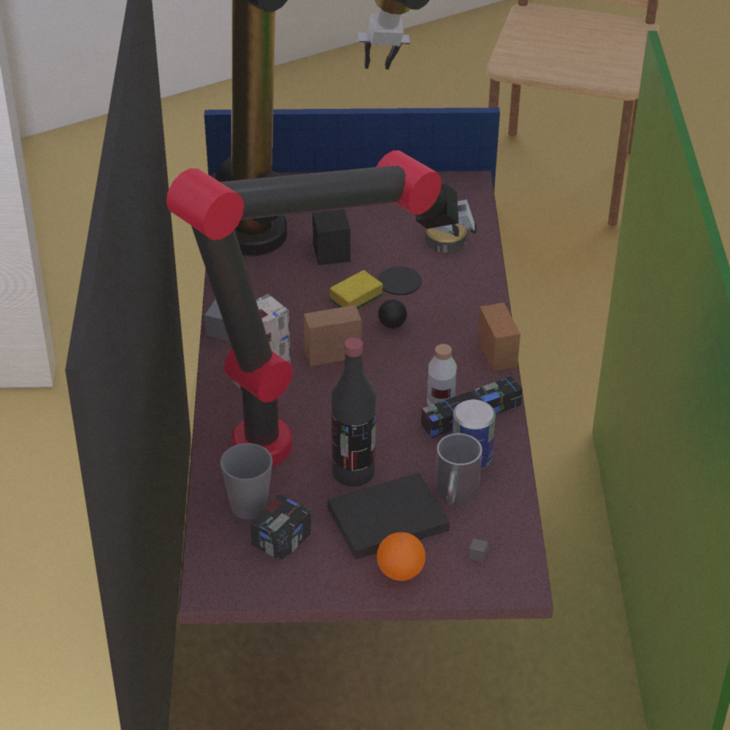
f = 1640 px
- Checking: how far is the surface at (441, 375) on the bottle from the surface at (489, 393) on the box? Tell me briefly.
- I'd say 0.3 ft.
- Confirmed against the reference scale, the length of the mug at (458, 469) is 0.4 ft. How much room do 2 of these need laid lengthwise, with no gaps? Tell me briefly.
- That comes to 0.8 ft.
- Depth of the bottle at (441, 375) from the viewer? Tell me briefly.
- The camera is 9.6 ft from the bottle at (441, 375).
